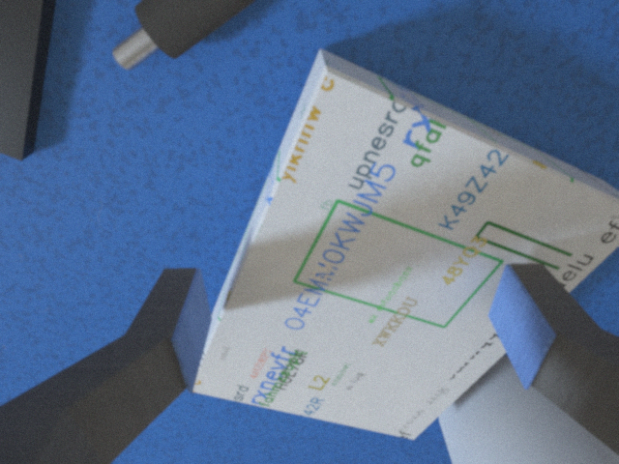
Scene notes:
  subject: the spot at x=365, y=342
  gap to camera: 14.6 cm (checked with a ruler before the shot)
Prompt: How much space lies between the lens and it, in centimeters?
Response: It's 14.6 cm.

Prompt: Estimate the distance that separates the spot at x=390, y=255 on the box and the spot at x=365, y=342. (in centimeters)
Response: Straight line: 4.1 cm.

